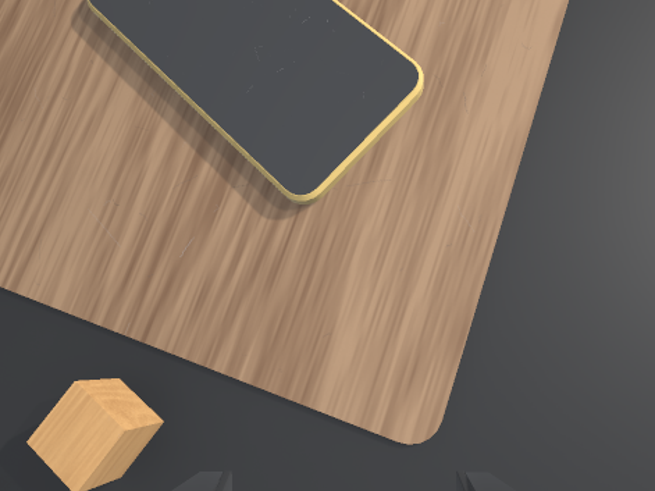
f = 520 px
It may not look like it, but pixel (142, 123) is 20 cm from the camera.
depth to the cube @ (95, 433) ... 15 cm
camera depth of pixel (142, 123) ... 20 cm
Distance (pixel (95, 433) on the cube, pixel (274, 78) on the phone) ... 13 cm
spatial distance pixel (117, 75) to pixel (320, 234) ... 11 cm
